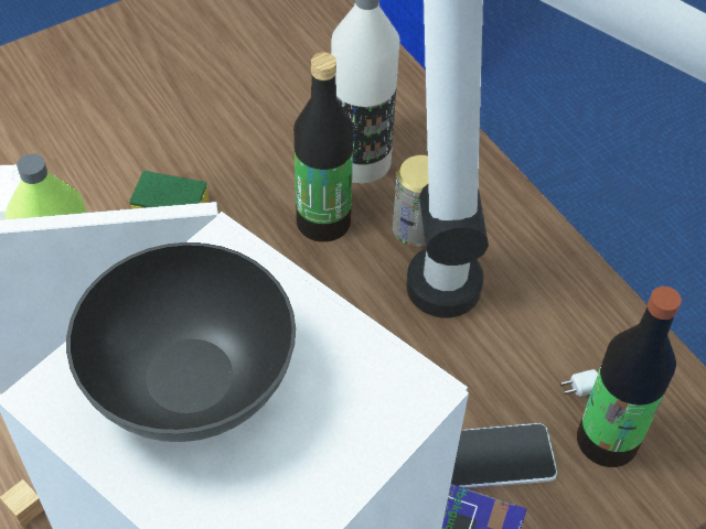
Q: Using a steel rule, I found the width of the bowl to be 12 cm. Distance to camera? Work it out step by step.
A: Actual size = 12.0 cm (as stated)
Edge pixels: (66, 342), (293, 342)
Size in the image = 293 - 66 = 227 px
Focal length ≈ 1160 px
Depth = focal length × actual size / size in the image = 1160 × 12.0 / 227 = 61.3 cm
